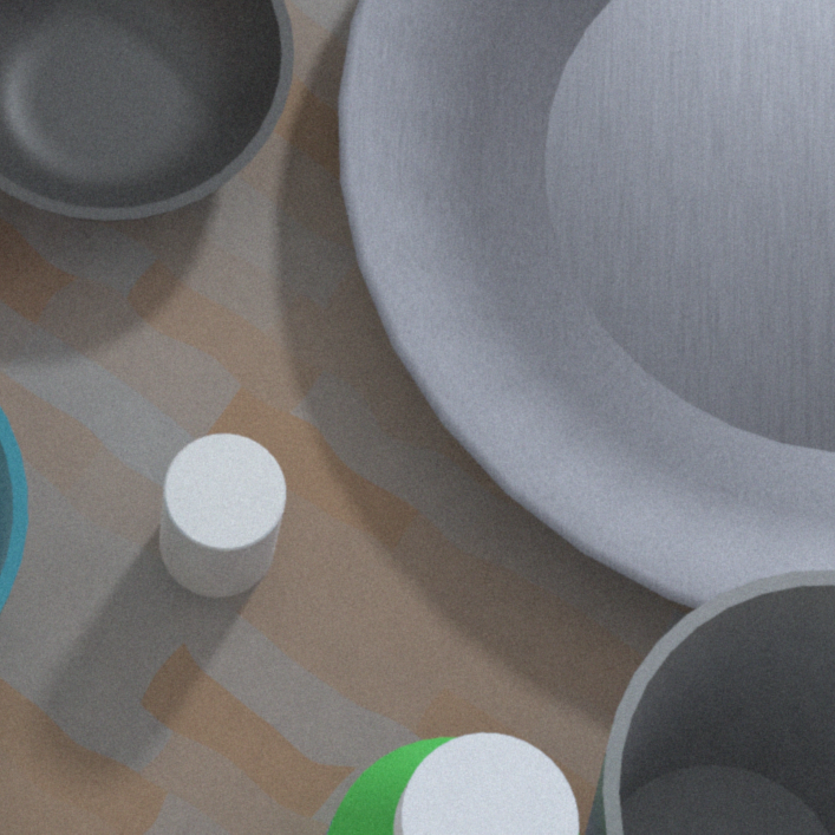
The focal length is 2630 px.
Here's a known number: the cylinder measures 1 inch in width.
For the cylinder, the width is 1 inch.
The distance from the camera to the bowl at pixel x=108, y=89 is 25 inches.
